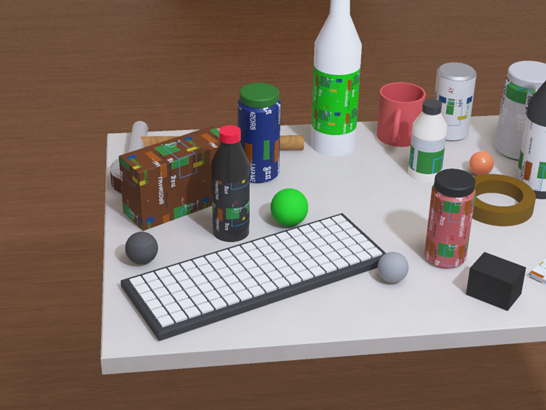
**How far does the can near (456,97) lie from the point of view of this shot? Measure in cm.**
170 cm

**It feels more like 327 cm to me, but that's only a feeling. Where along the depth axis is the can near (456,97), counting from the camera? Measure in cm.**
170 cm

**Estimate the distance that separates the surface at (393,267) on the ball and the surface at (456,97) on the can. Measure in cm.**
44 cm

